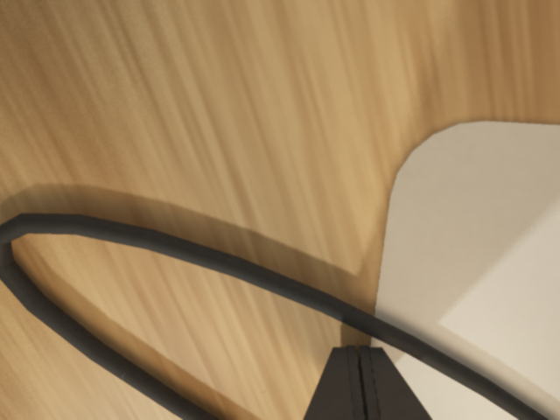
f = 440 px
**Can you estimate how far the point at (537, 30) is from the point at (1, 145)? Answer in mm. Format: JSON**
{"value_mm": 113}

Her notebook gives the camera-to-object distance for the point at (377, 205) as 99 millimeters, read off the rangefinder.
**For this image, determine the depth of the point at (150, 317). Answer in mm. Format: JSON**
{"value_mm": 116}

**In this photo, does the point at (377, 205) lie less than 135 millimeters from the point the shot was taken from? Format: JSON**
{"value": true}

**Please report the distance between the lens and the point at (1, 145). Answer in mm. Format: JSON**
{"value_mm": 100}

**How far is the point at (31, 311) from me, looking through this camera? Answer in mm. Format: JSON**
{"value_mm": 111}

